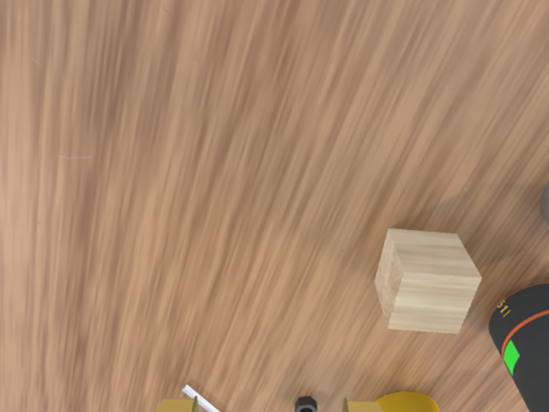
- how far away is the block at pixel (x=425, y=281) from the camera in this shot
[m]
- approximately 0.203 m
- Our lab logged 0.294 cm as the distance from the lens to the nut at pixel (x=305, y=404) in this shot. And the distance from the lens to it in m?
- I think there's been a mix-up: it looks like 0.294 m, not 0.294 cm.
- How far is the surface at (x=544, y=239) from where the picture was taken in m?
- approximately 0.234 m
